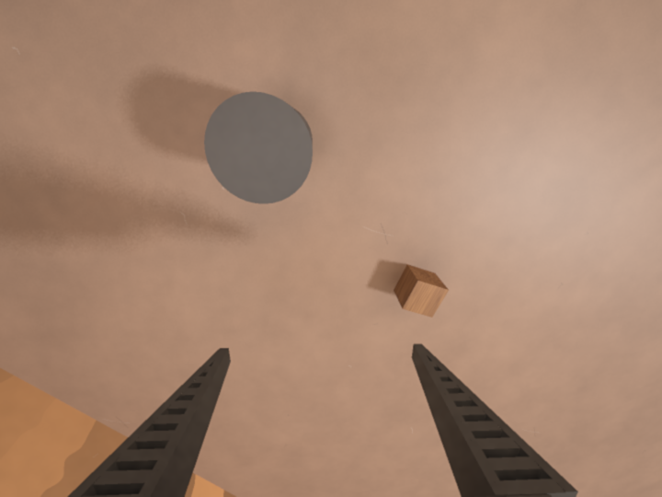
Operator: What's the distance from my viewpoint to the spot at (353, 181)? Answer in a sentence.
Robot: The distance between the lens and the spot at (353, 181) is 19 centimetres.
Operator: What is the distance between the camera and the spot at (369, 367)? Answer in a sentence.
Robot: The spot at (369, 367) is at a depth of 25.9 centimetres.
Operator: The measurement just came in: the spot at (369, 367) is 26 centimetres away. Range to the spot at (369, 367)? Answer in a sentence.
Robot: The camera is separated from the spot at (369, 367) by 26 centimetres.
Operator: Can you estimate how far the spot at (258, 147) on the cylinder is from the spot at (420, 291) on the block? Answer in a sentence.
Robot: A string stretched from the spot at (420, 291) on the block to the spot at (258, 147) on the cylinder would measure 14.3 centimetres.
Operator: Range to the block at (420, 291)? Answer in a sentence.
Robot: The camera is separated from the block at (420, 291) by 20 centimetres.
